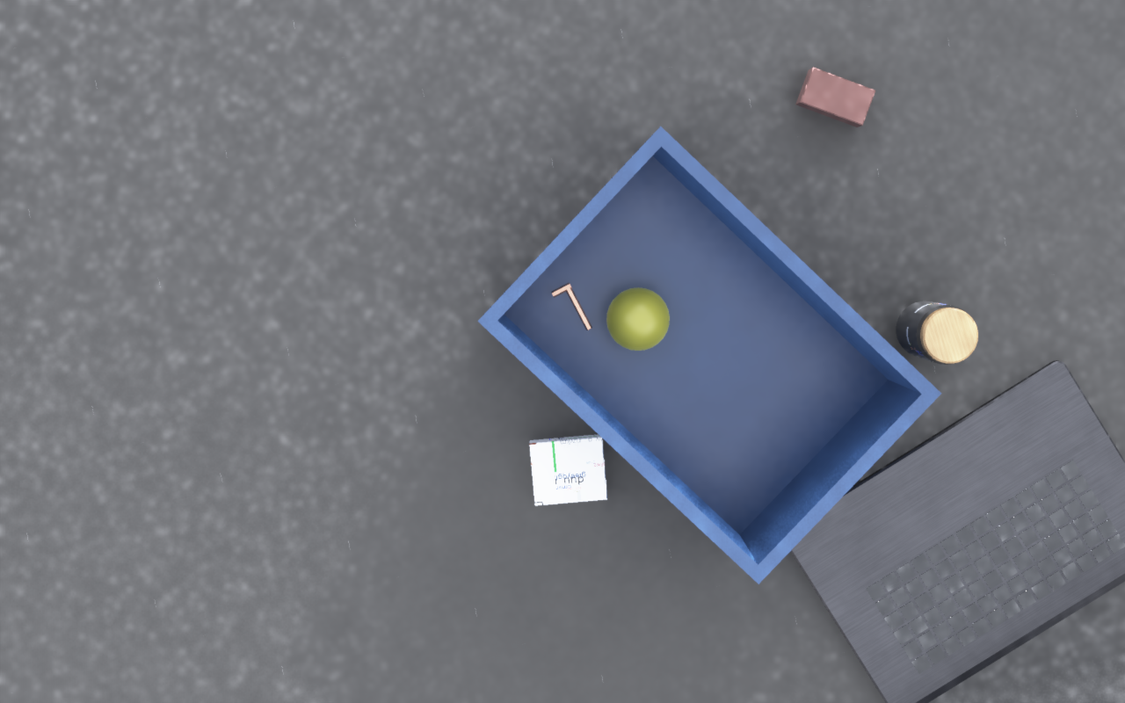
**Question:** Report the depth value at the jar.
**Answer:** 1.68 m.

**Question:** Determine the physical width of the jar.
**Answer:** 0.06 m.

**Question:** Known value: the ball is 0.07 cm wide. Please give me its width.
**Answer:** I think there's been a mix-up: it looks like 0.07 m, not 0.07 cm.

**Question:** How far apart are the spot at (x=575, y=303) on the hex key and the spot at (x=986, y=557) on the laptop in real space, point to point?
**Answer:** 0.52 m.

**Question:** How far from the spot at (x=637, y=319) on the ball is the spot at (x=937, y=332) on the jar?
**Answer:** 0.3 m.

